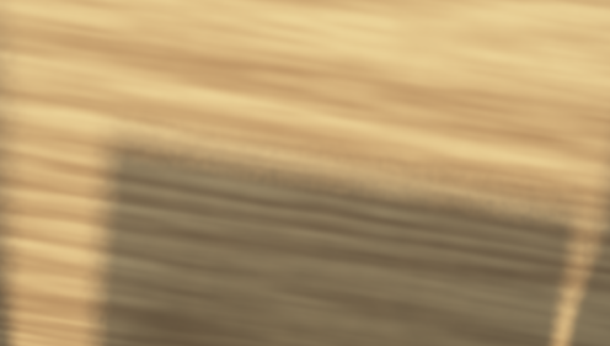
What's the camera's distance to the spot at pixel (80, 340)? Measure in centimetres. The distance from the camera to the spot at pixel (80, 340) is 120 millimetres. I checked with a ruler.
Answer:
12 centimetres
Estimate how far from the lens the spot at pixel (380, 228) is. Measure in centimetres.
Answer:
11.3 centimetres
